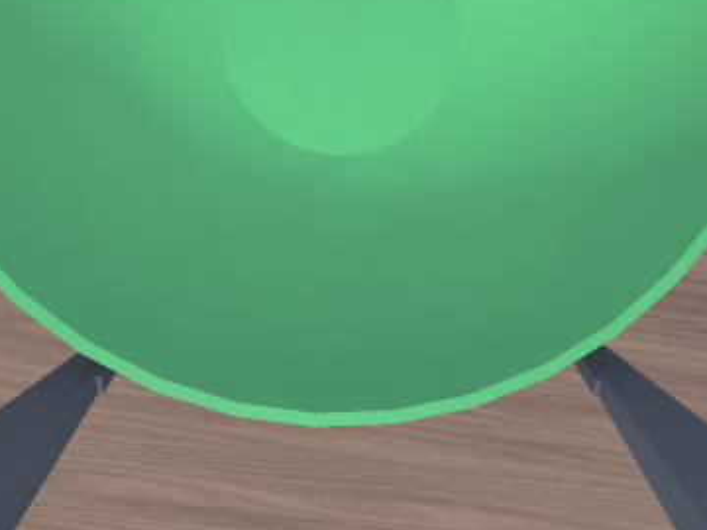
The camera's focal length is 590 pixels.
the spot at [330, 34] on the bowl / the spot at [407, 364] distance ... 11.1 cm.
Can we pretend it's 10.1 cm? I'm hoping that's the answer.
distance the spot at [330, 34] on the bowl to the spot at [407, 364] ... 11.1 cm.
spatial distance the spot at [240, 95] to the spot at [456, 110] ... 7.3 cm.
